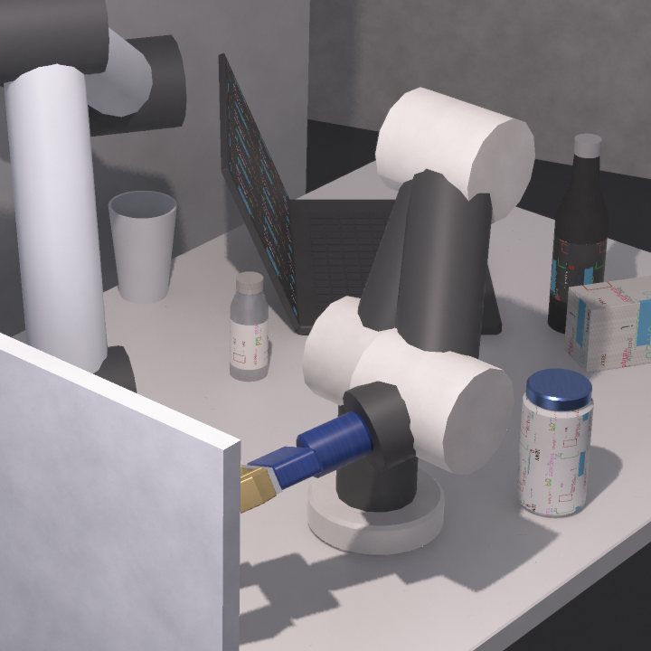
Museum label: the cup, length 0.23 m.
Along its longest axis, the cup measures 0.23 m.
